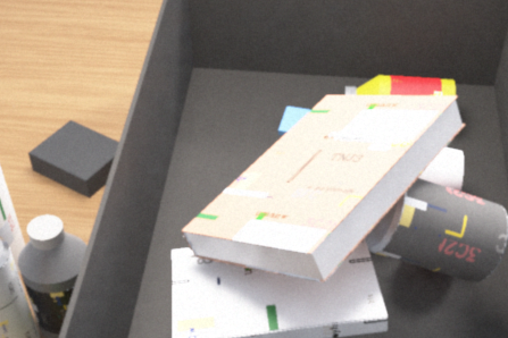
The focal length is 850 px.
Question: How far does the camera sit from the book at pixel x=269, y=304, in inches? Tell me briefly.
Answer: Roughly 27.6 in.

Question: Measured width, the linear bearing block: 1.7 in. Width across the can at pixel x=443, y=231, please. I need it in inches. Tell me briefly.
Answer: Around 2.8 in across.

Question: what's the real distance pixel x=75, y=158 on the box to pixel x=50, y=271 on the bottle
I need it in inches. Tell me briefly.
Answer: Straight line: 9.5 in.

